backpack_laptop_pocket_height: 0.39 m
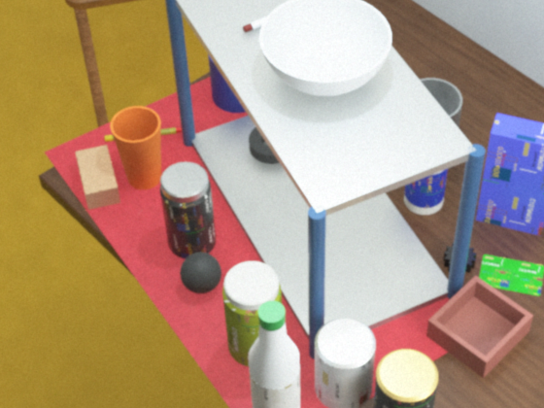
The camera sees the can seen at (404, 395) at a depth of 1.36 m.
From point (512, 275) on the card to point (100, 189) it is 0.6 m.
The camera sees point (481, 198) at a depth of 1.63 m.
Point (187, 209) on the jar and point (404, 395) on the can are 0.39 m apart.
